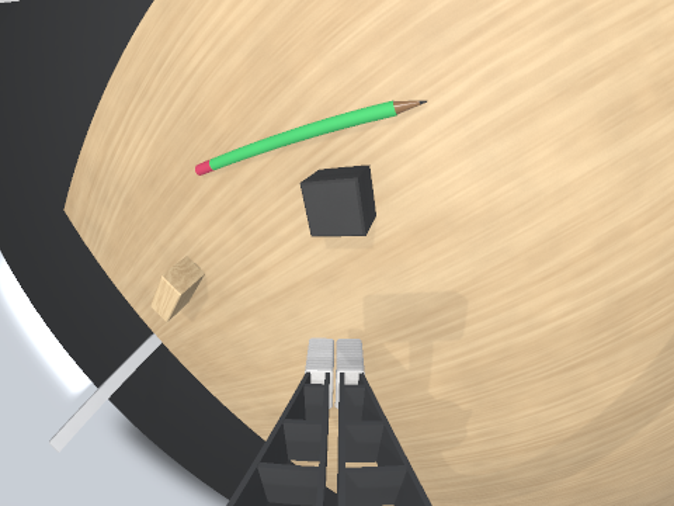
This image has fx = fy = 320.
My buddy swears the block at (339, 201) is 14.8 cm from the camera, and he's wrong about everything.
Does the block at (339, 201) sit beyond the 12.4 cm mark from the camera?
Yep.
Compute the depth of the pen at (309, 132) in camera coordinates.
15.8 cm.
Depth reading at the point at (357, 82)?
14.5 cm.
